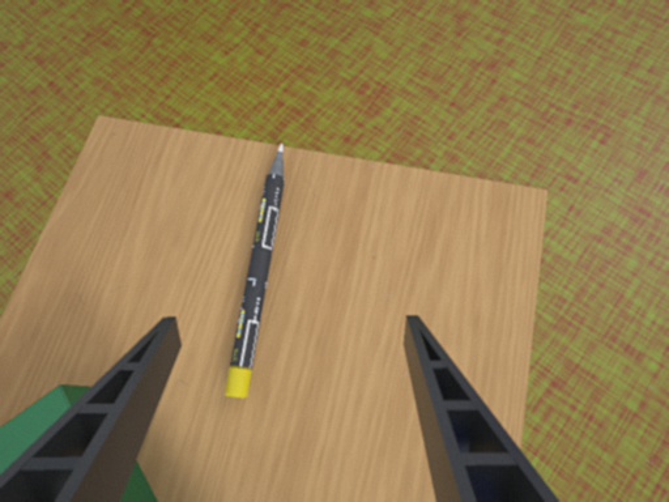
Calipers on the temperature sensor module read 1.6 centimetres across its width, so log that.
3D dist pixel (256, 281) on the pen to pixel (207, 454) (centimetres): 7.6
